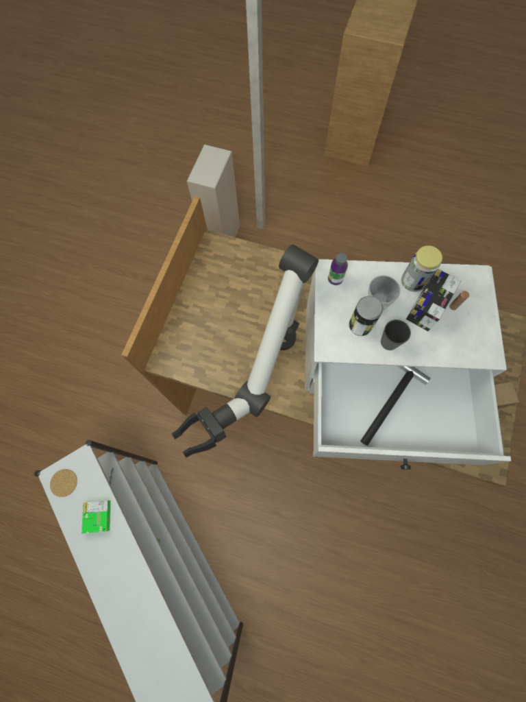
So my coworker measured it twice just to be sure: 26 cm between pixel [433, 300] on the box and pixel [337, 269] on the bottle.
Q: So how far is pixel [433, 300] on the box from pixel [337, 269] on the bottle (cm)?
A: Straight line: 26 cm.
